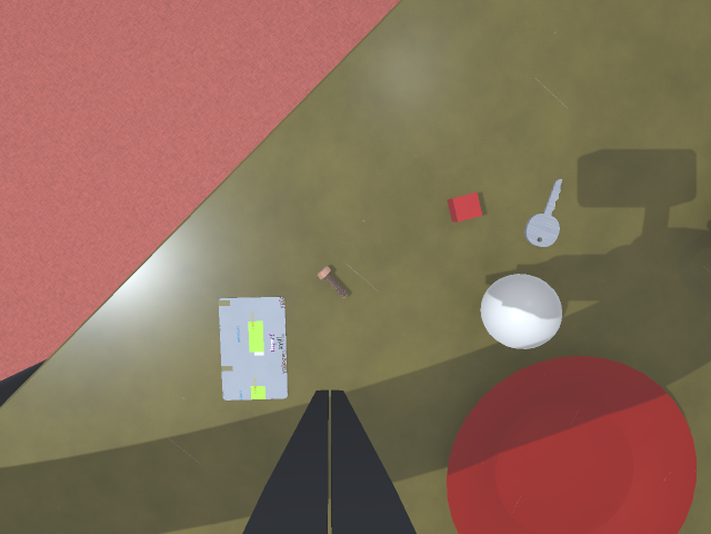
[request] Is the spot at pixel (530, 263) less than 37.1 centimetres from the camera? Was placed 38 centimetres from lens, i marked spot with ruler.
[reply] no
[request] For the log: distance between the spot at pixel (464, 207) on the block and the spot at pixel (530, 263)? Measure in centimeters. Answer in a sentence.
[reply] Between the spot at pixel (464, 207) on the block and the spot at pixel (530, 263), the distance is 8 centimetres.
